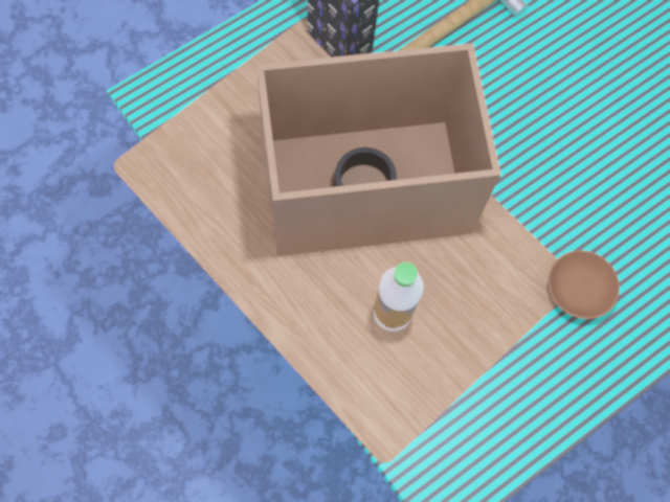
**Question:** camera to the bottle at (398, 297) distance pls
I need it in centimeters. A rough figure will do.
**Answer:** 125 cm

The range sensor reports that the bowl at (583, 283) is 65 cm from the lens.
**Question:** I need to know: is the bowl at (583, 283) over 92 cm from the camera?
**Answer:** No

